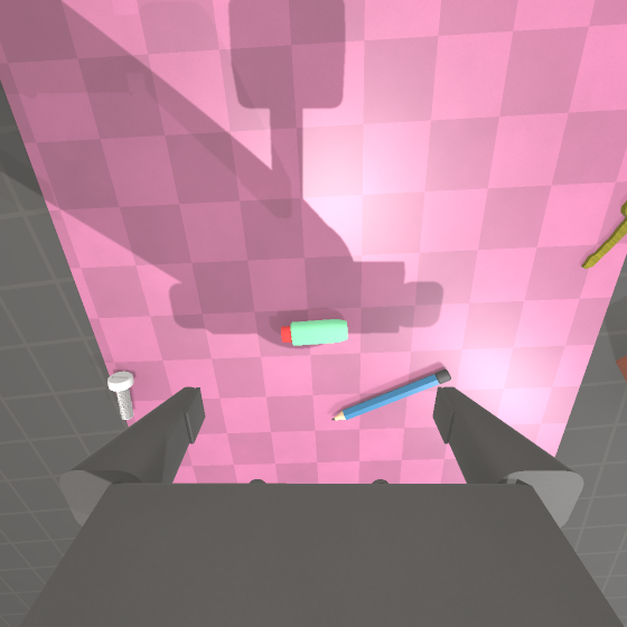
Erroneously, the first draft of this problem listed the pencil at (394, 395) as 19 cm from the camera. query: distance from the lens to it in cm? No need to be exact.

~23 cm.

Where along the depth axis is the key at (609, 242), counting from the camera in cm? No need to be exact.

~19 cm.

